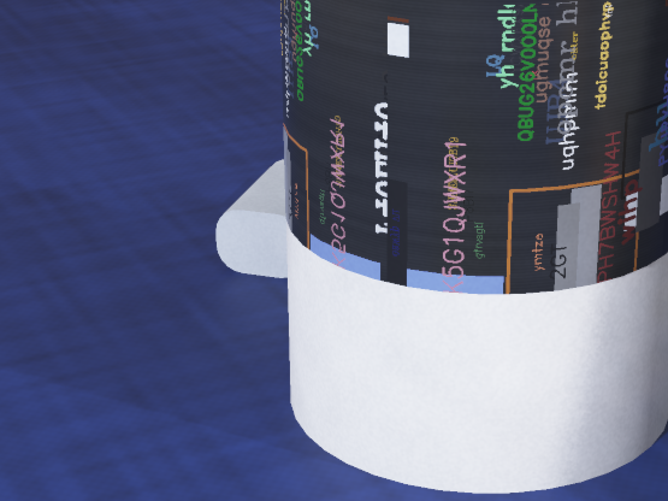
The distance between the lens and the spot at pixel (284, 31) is 0.31 metres.
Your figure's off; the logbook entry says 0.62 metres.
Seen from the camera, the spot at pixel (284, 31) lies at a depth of 0.62 metres.
